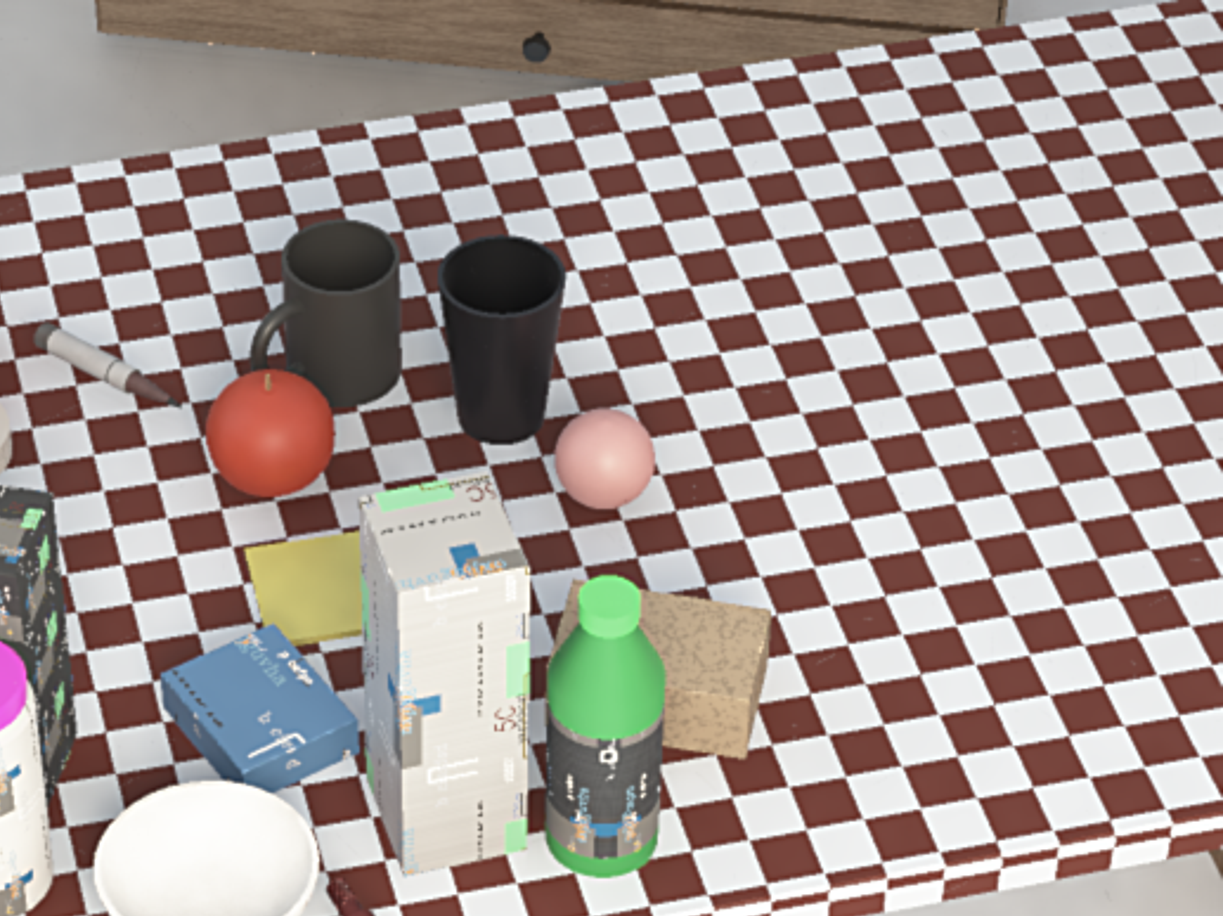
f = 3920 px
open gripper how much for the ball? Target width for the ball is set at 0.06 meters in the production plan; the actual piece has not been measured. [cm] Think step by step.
Depth: about 219.3 cm
Edges: (554, 458), (654, 458)
Size in the image = 654 - 554 = 100 px
Physical size = depth * size in the image / focal length = 219.3 * 100 / 3920 = 5.6 cm
